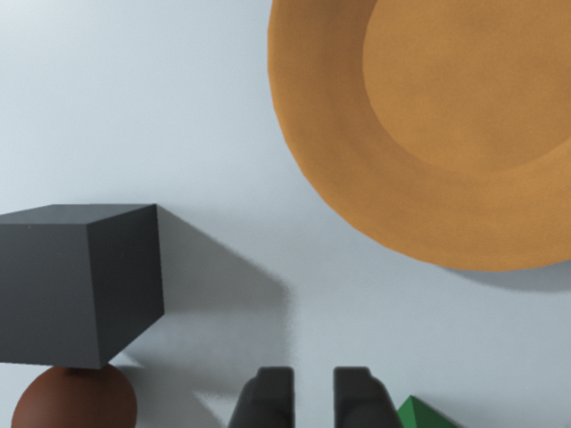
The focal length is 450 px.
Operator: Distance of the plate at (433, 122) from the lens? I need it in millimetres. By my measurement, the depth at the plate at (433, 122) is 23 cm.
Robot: That's given as 230 mm.
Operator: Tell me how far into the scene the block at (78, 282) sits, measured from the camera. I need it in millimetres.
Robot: It's 207 mm away.
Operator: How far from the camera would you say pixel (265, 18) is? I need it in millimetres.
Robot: 242 mm.
